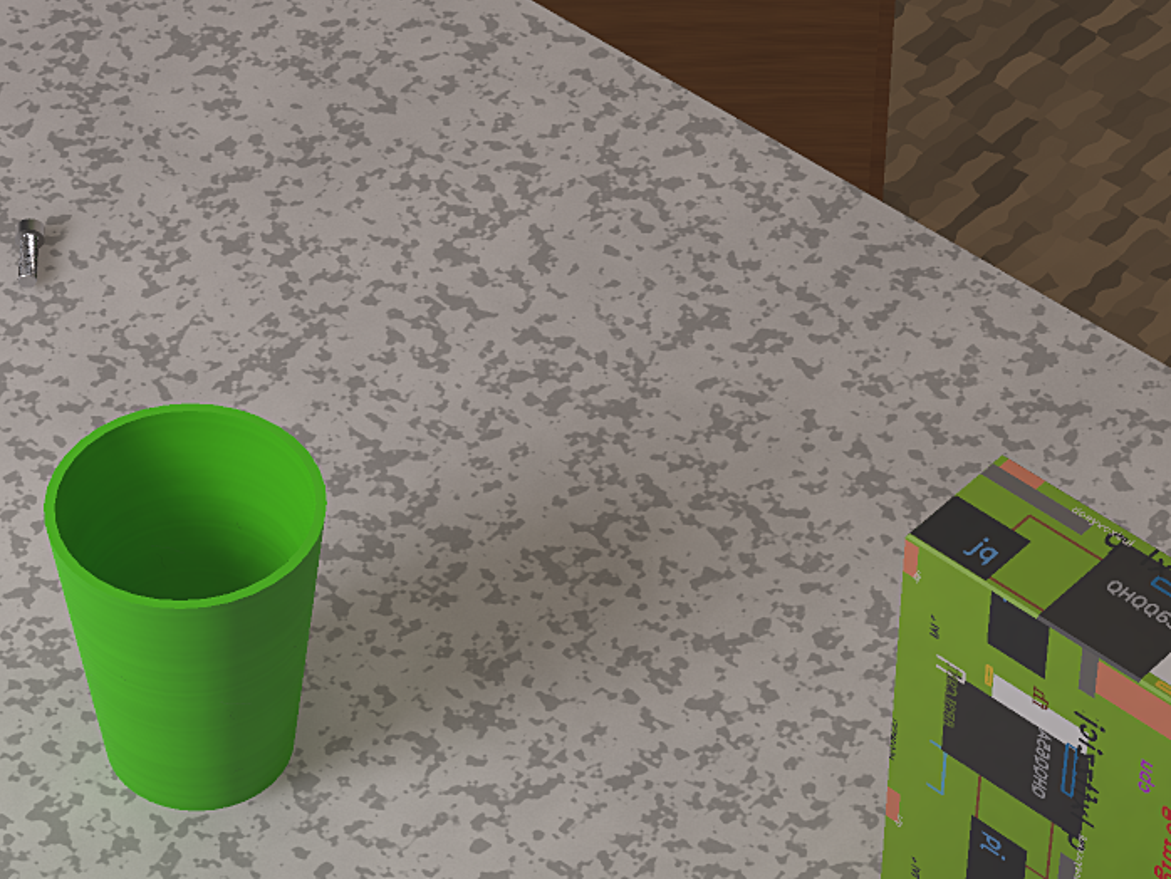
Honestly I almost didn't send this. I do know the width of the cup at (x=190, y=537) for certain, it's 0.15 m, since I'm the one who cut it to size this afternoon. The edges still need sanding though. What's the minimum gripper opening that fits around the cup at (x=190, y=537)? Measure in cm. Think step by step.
True span ≈ 15.0 cm (your figure)
So the width is 15.0 cm.
